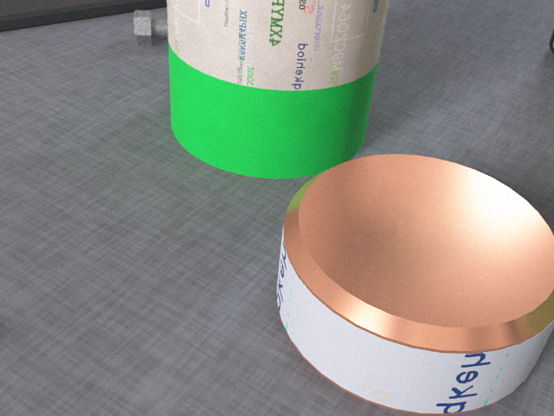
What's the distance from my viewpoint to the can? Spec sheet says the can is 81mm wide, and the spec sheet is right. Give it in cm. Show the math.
Physical span = 8.1 cm (as stated)
Edge pixels: (285, 217), (543, 347)
Apparent span = sqrt((543 - 285)^2 + (347 - 217)^2) = 289 px
Focal length: about 650 px
Distance = focal length * physical span / apparent span = 650 * 8.1 / 289 = 18.2 cm
